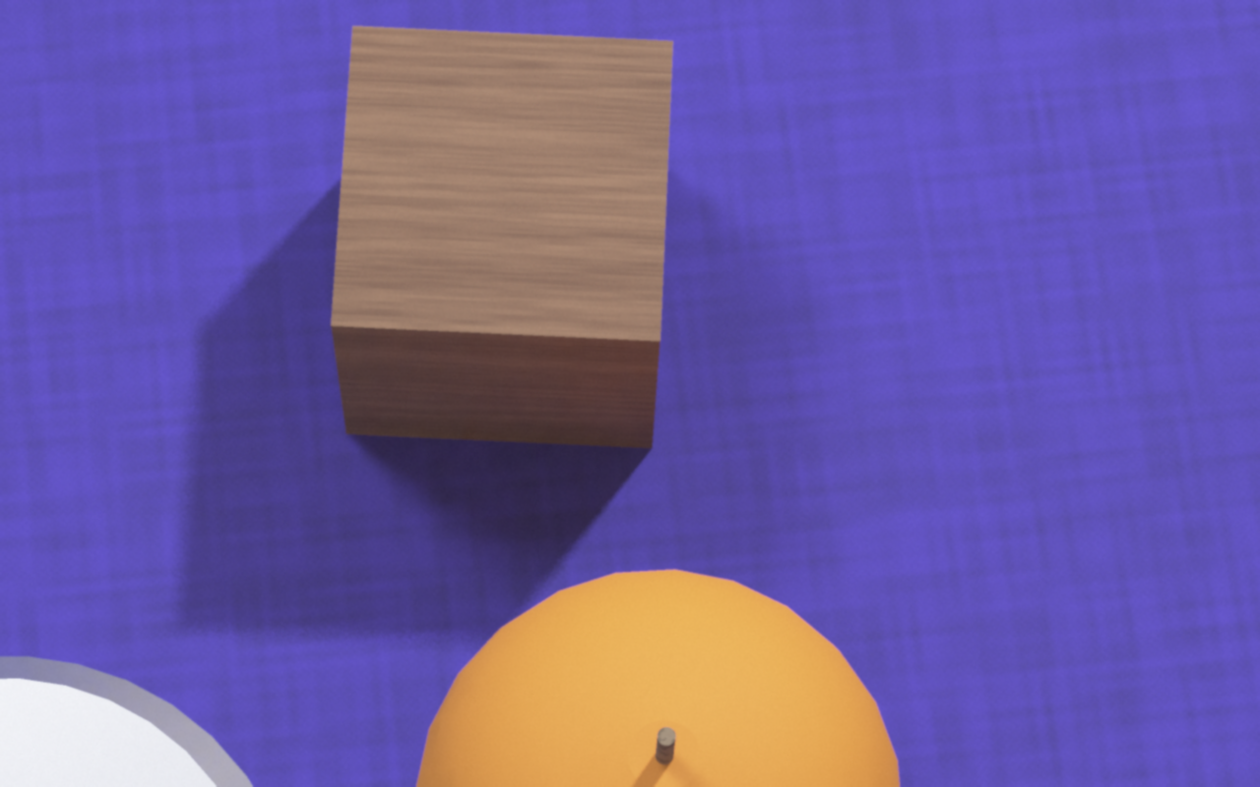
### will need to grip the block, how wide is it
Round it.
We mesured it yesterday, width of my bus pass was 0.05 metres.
0.05 metres

